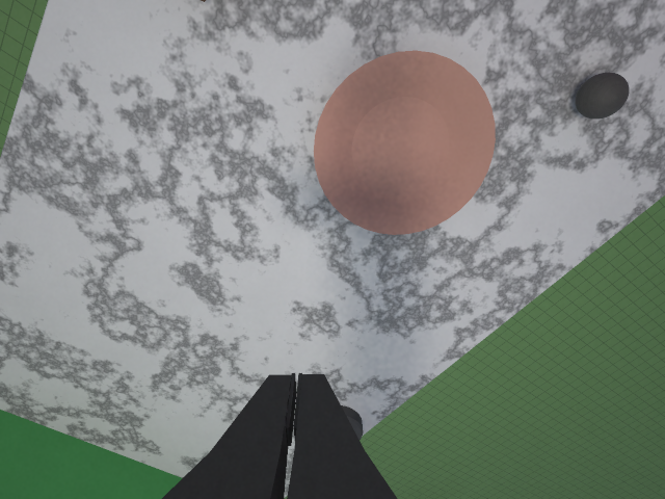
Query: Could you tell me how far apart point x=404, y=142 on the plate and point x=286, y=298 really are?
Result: 241 millimeters.
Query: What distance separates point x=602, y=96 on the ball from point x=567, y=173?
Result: 89 millimeters.
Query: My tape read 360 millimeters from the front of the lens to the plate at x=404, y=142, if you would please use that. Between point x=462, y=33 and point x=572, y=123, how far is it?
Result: 145 millimeters.
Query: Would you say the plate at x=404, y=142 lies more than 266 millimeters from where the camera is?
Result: Yep.
